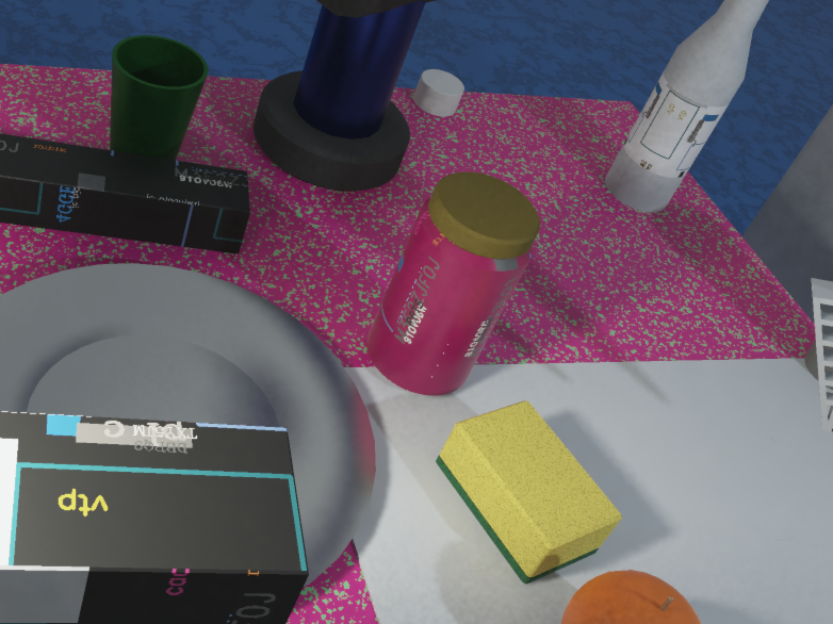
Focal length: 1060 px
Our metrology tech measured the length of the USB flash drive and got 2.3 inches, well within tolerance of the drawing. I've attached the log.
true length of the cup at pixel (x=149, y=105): 3.4 inches
